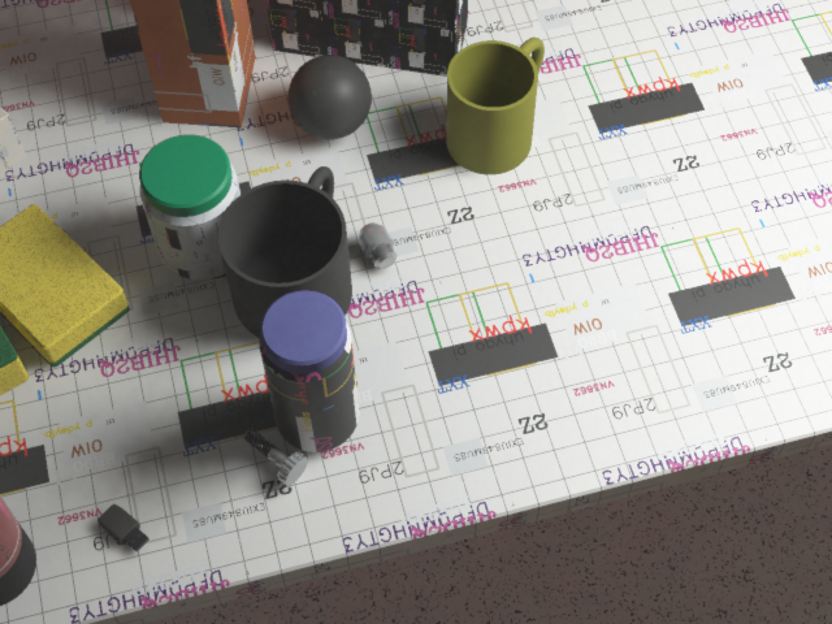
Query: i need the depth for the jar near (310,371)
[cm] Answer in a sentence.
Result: The camera is separated from the jar near (310,371) by 87.7cm.
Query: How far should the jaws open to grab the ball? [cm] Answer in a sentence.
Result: For the ball, the width is 6.6cm.
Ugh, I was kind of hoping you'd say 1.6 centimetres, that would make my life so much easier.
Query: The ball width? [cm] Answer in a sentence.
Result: Edge to edge, the ball spans 6.6cm.
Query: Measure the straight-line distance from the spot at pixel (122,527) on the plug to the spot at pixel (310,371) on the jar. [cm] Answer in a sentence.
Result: Measured point to point, the spot at pixel (122,527) on the plug and the spot at pixel (310,371) on the jar are 18.5cm apart.
